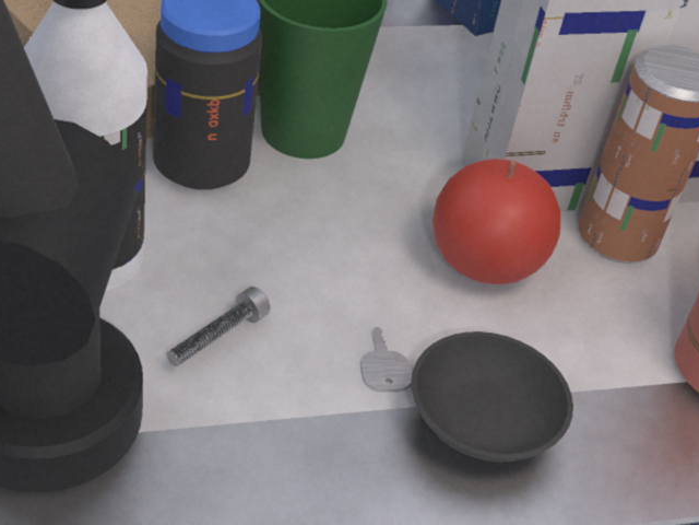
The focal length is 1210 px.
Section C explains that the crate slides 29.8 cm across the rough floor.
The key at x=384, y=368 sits 67.8 cm from the camera.
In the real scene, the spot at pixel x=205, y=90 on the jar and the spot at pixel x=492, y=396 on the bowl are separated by 24.3 cm, point to point.
